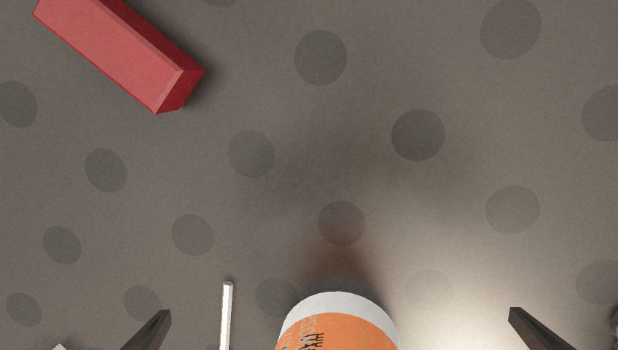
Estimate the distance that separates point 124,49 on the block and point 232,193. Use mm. About 65mm.
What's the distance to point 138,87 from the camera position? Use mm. It's 129mm away.
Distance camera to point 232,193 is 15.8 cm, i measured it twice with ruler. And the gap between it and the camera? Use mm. The answer is 158mm.
